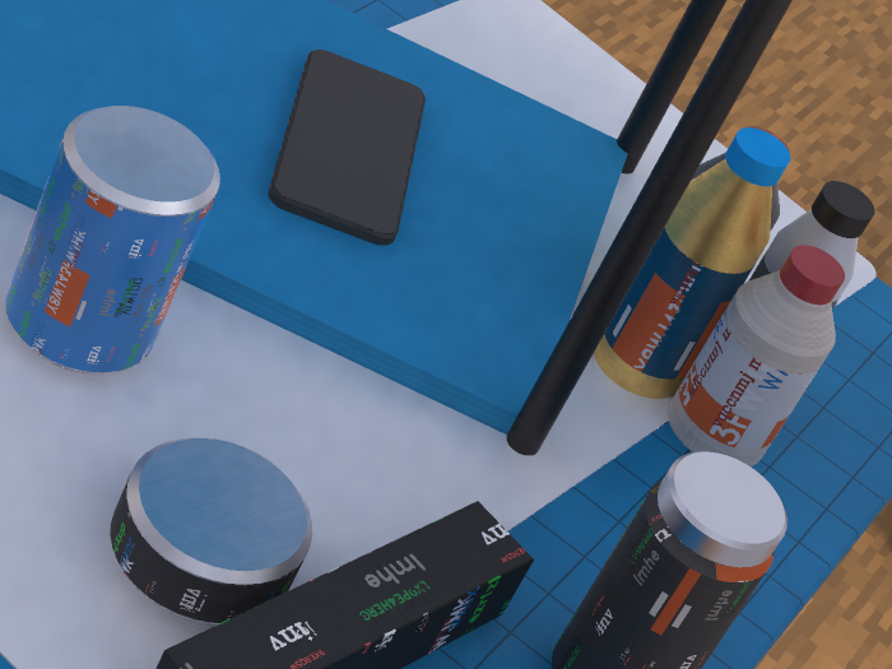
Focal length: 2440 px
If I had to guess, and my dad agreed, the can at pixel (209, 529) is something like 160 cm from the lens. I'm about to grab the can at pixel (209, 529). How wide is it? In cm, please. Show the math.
Depth ~ 105.7 cm
Endpoints: (124, 488), (296, 574)
Apparent span = sqrt((296 - 124)**2 + (574 - 488)**2) = 192 px
True span = depth * apparent span / focal length = 105.7 * 192 / 2440 = 8.3 cm
